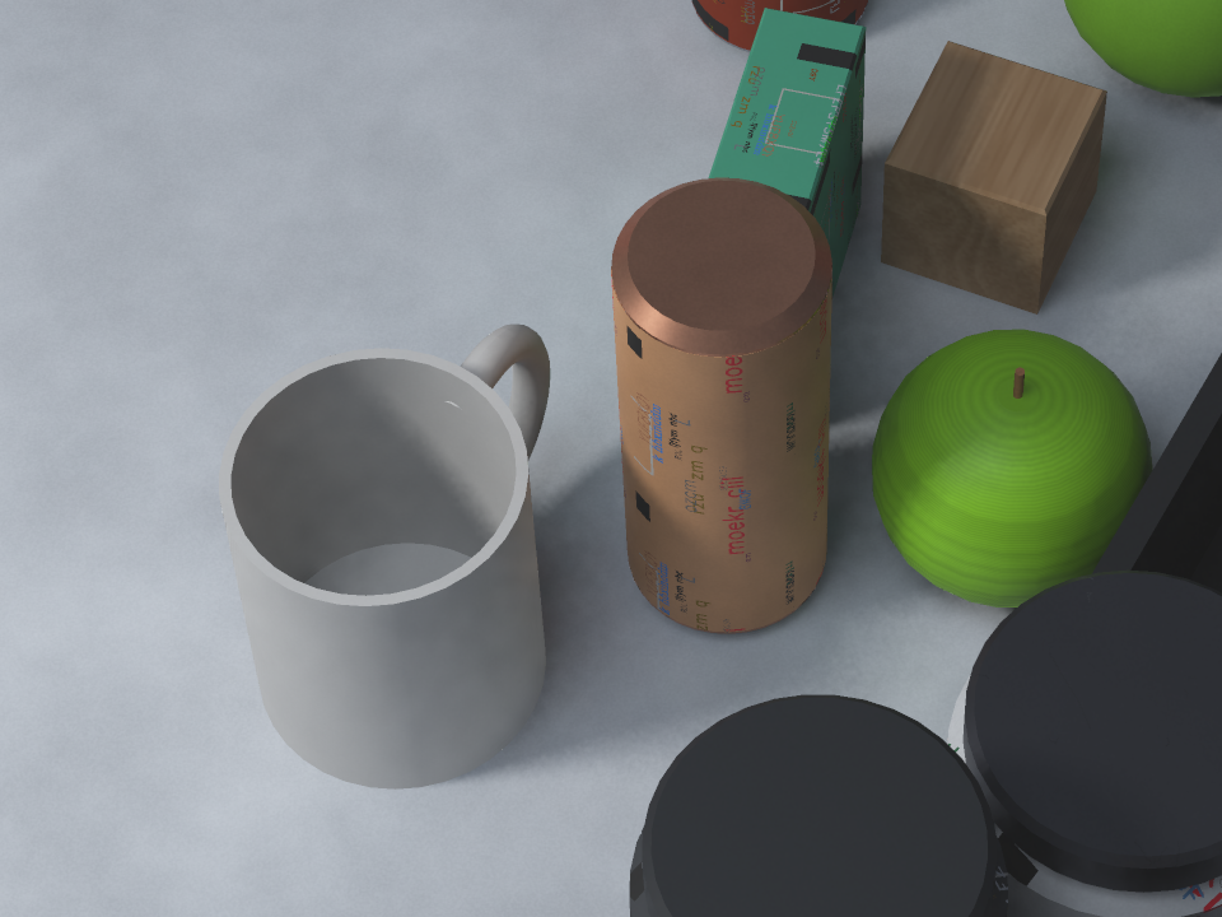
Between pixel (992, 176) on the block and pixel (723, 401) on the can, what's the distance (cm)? 15.2 centimetres
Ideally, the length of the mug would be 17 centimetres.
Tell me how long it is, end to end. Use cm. 11.6 centimetres
